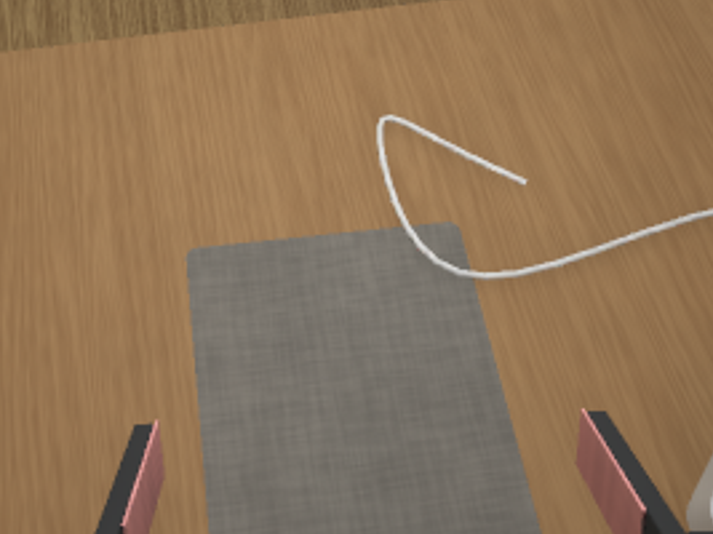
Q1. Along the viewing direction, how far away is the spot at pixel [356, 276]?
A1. 22 in

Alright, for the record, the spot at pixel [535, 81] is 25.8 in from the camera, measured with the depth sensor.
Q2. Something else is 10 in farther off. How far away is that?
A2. 35.8 in

